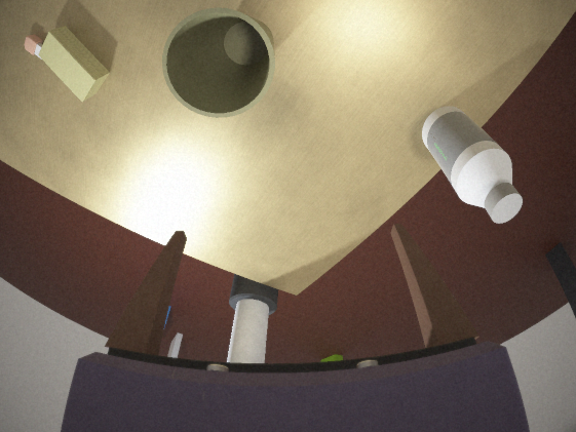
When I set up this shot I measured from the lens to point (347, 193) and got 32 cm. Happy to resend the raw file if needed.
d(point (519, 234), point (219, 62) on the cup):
195.6 cm
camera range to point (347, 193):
32 cm
